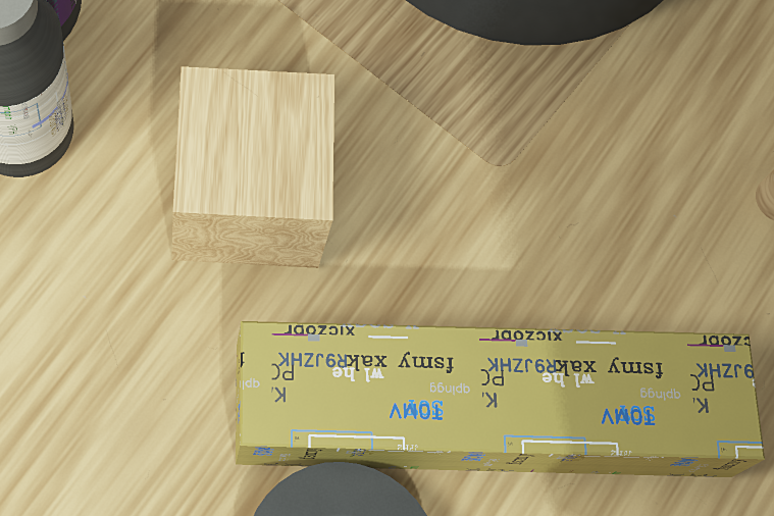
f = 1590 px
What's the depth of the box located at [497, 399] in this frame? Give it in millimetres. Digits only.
567
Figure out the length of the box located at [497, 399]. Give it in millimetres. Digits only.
186
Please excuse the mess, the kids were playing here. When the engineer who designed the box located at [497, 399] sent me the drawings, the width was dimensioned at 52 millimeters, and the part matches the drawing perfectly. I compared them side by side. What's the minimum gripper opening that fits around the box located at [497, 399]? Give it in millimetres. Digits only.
52
